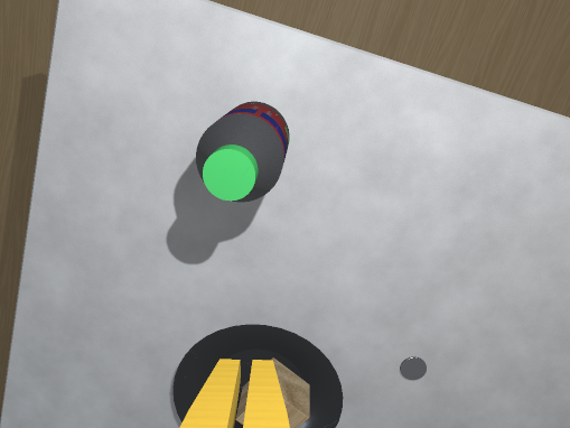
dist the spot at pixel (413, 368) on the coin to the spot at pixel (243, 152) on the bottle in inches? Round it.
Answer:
approx. 11 inches
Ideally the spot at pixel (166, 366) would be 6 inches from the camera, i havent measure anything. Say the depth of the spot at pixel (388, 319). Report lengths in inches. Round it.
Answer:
approx. 17 inches
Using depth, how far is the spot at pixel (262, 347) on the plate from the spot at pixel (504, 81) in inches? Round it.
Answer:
approx. 38 inches
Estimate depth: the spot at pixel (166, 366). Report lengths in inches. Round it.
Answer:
approx. 19 inches
